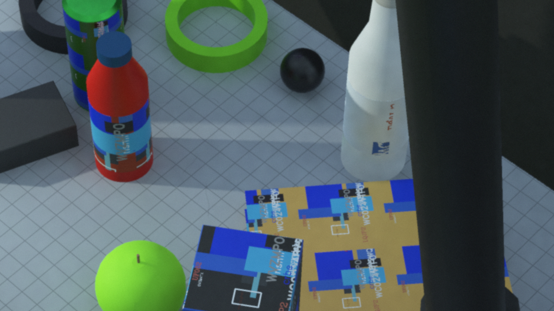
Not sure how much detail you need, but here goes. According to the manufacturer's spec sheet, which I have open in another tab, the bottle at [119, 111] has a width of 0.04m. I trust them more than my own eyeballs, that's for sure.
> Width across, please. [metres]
0.04m
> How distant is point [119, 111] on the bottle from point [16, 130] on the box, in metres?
0.1m
